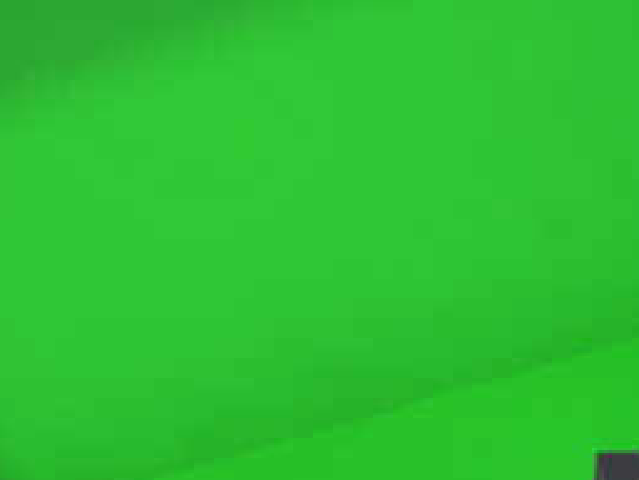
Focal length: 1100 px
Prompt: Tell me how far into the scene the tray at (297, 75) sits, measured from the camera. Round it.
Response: approx. 20 cm

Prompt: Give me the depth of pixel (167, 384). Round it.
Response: approx. 23 cm

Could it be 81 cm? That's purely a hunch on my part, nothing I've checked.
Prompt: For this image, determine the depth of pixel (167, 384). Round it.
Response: approx. 23 cm

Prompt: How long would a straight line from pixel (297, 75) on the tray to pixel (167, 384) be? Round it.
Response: approx. 7 cm

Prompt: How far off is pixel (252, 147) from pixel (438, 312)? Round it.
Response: approx. 5 cm

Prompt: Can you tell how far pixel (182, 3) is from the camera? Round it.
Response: approx. 19 cm

